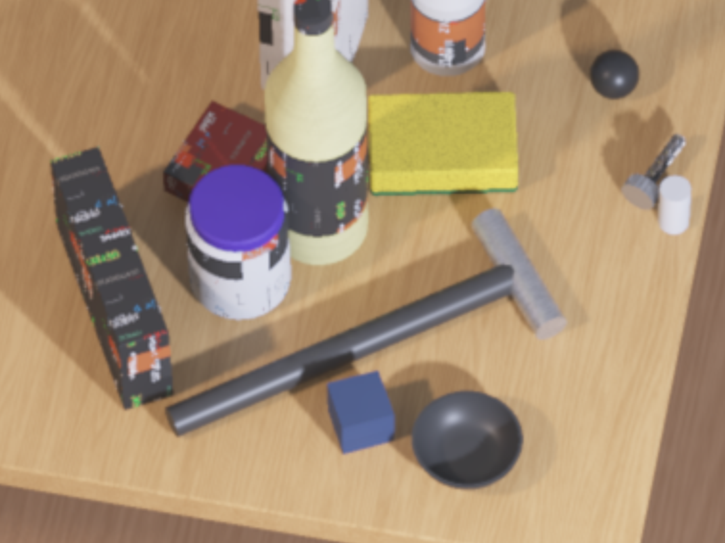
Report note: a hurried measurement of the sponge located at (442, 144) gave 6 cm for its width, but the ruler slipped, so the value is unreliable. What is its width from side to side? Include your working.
Depth ≈ 472.1 cm
Edge pixels: (441, 95), (444, 193)
Size in pixels = √((444 - 441)² + (193 - 95)²) = 98 px
Focal length ≈ 6060 px
True size = depth × size in pixels / focal length = 472.1 × 98 / 6060 = 7.6 cm
